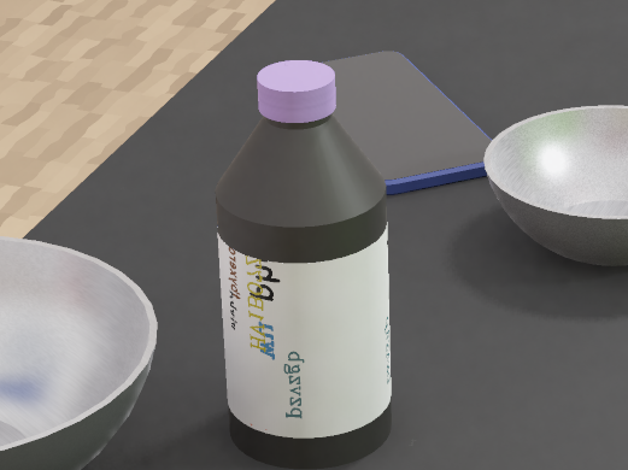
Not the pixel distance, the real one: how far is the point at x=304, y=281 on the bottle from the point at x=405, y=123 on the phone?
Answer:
~32.3 cm.
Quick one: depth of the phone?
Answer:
~133.7 cm.
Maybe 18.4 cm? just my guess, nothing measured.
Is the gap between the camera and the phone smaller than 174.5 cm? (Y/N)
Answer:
Y.
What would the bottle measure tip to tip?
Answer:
~16.5 cm.
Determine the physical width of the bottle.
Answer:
~6.6 cm.
